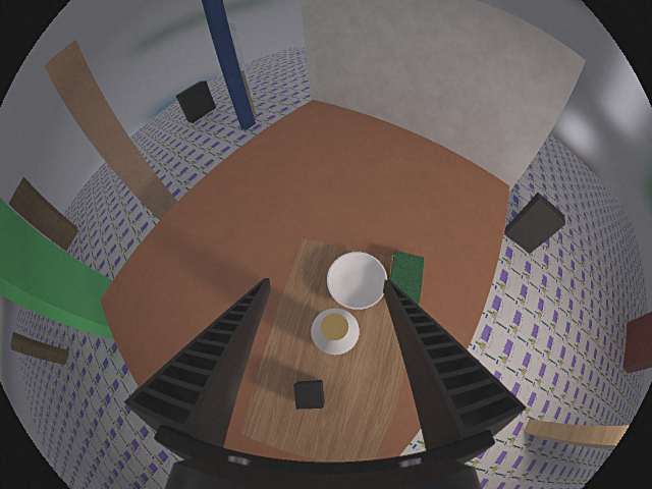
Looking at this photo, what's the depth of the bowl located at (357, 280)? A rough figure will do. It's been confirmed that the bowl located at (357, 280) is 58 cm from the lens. 58 cm
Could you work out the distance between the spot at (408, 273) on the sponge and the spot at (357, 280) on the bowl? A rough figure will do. approx. 14 cm
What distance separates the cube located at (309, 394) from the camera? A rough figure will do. approx. 40 cm
